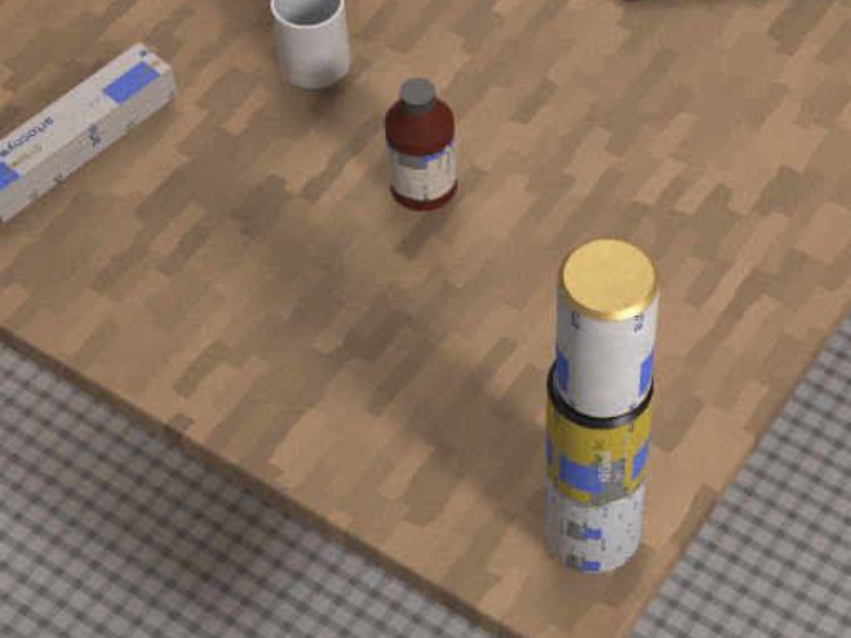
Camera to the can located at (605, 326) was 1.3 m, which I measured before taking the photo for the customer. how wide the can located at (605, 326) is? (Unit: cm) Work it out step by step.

Distance from the camera = 130.0 cm, as given
Edge pixels: (558, 327), (656, 329)
Apparent size = sqrt((656 - 558)^2 + (329 - 327)^2) = 98 px
Focal length ≈ 1990 px
Actual size = distance from the camera * apparent size / focal length = 130.0 * 98 / 1990 = 6.4 cm
